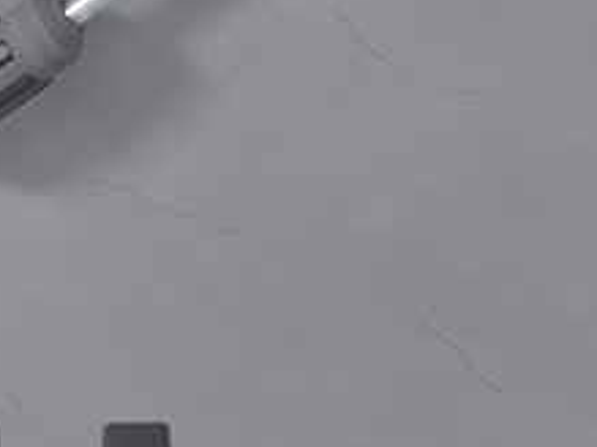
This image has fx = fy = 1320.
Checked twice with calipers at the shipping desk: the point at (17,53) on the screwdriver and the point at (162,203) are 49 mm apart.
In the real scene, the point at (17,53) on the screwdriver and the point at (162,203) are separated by 49 mm, point to point.
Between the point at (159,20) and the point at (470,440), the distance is 126 mm.
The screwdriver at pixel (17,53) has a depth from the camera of 209 mm.
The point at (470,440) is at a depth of 299 mm.
